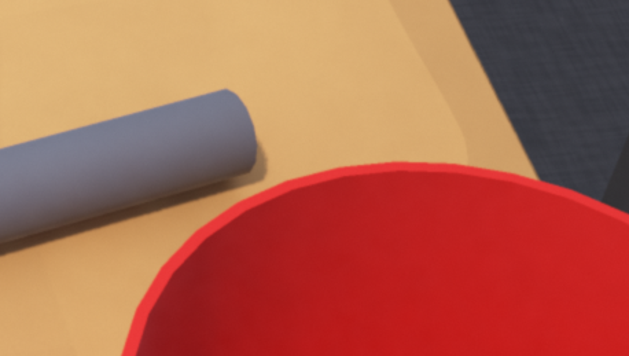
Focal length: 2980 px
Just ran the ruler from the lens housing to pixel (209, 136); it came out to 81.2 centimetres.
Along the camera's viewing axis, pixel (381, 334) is 75.8 centimetres out.
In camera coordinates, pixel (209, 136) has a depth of 81.2 centimetres.
